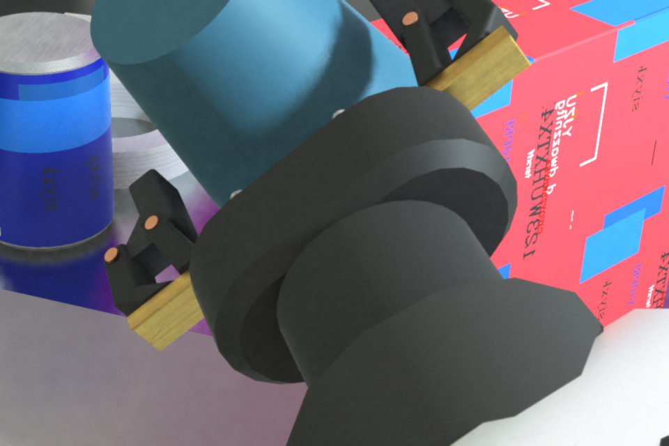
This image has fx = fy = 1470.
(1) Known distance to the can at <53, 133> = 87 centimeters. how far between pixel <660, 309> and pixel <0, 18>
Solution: 62.7 centimeters
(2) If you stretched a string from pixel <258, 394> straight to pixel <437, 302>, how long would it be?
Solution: 45 centimeters
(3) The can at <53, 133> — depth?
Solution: 87 centimeters
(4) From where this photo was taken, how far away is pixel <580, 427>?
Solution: 31.1 centimeters
